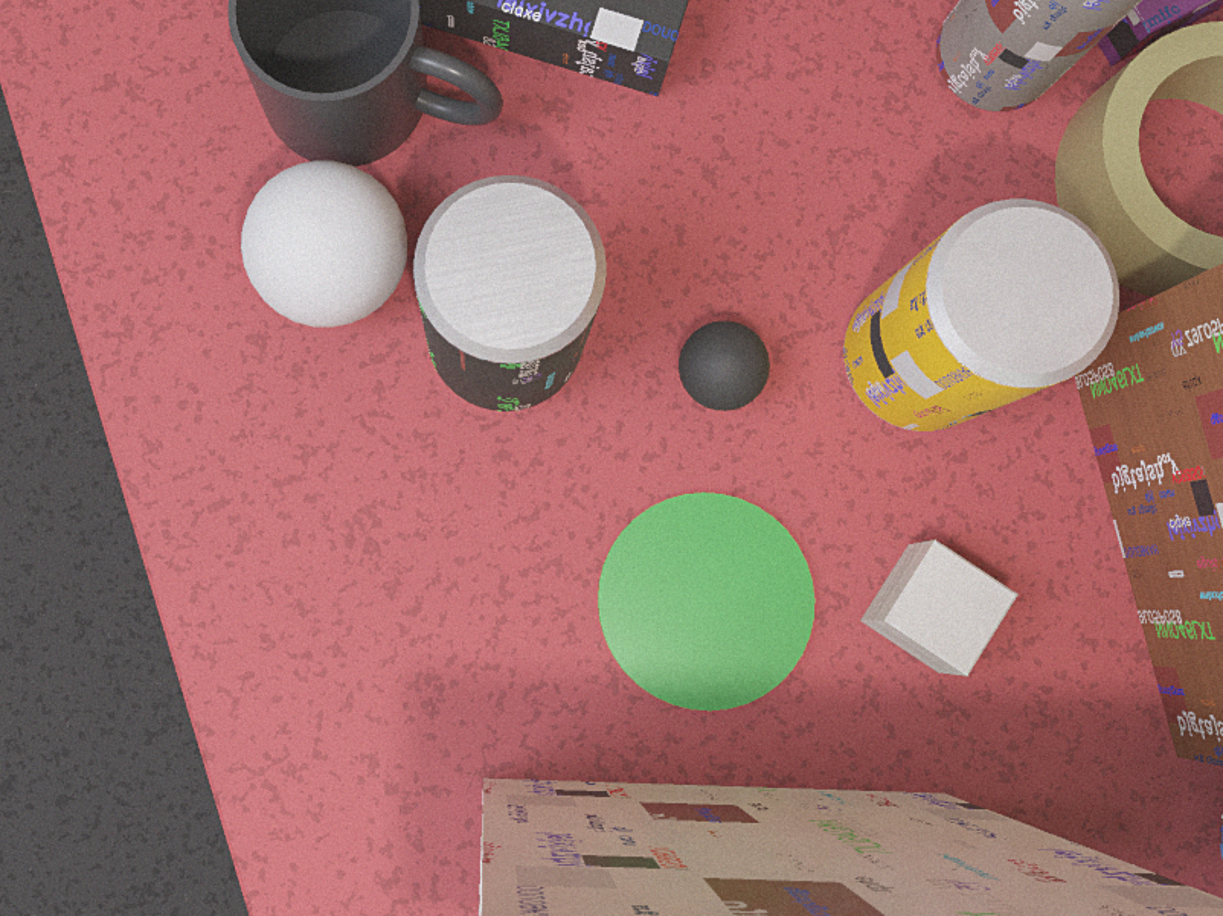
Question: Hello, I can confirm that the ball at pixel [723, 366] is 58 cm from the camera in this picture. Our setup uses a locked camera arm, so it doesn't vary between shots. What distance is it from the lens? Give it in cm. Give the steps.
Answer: Depth: about 58.0 cm, as given
Answer: 58.0 cm
